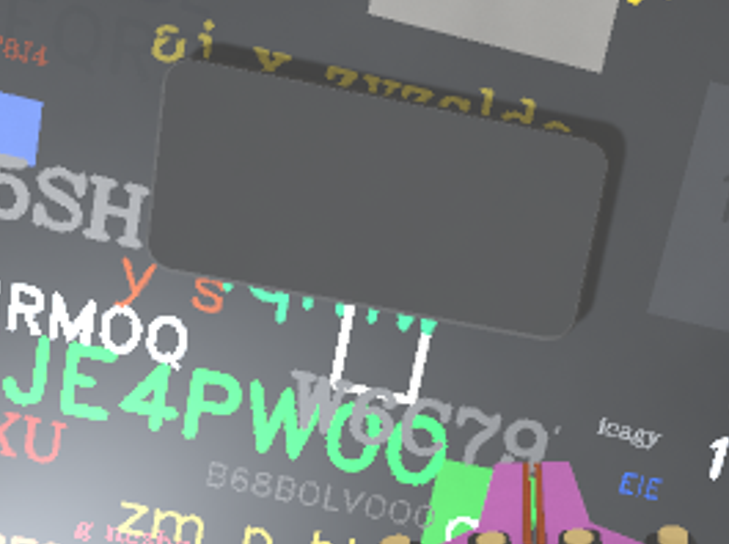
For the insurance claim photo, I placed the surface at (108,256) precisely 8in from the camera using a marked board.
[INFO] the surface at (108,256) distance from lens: 8in
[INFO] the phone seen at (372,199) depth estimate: 7in
